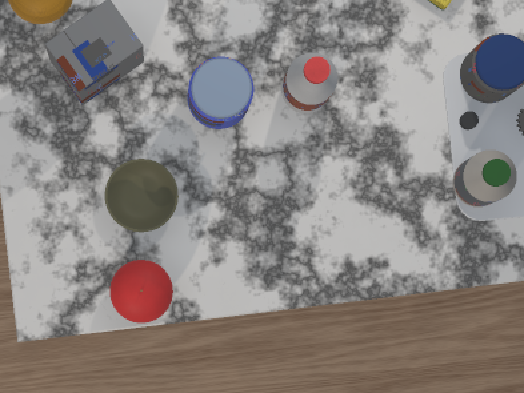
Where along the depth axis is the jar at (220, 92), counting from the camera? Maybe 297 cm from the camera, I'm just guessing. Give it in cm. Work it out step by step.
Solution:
Real size ≈ 7.6 cm
Edges: (188, 93), (252, 93)
Size in the image = 252 - 188 = 64 px
Focal length ≈ 2730 px
Depth = focal length * real size / size in the image = 2730 * 7.6 / 64 = 324.2 cm
